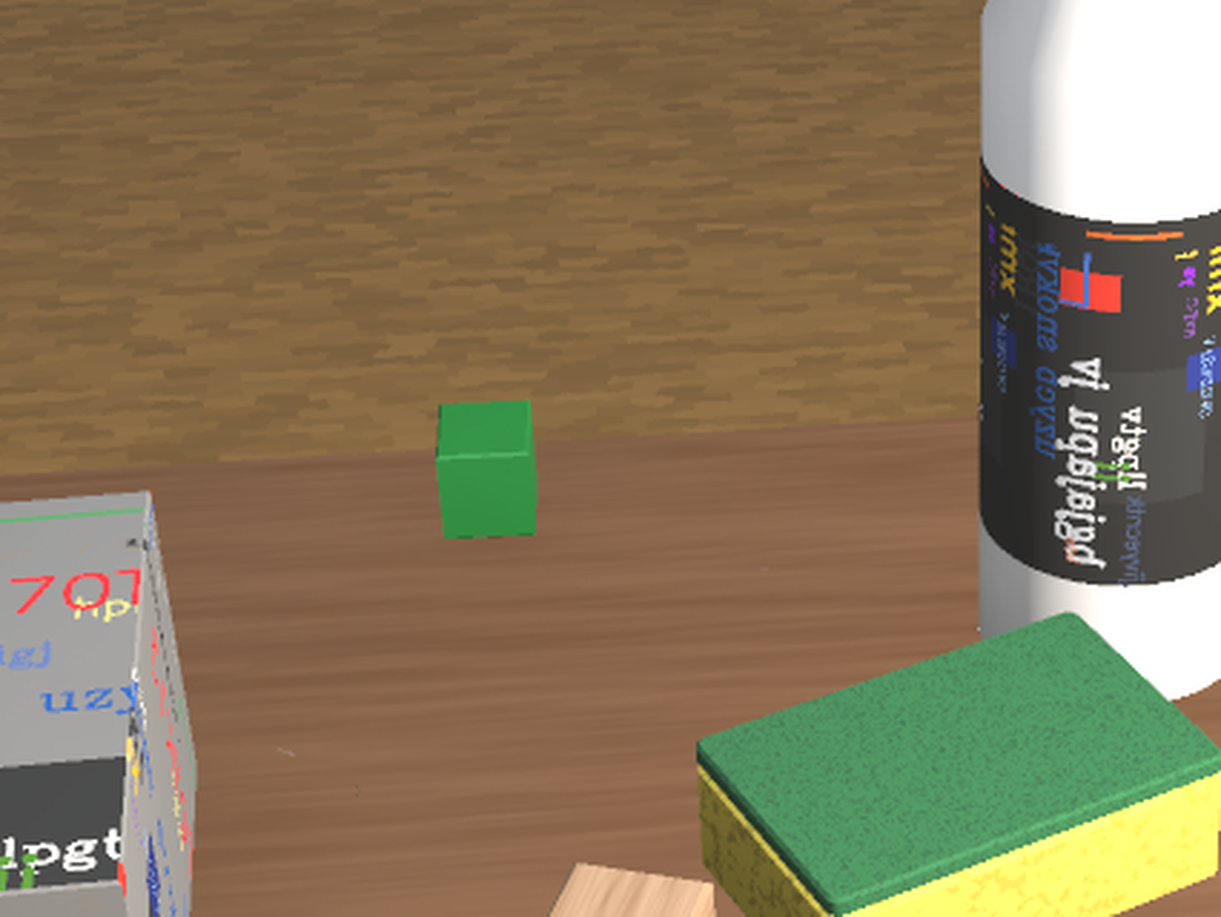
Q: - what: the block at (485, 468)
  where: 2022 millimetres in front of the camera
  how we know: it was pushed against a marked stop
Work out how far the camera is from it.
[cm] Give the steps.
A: Depth = 202.2 cm (as stated)
There's nothing to calculate: the depth is 202.2 cm.
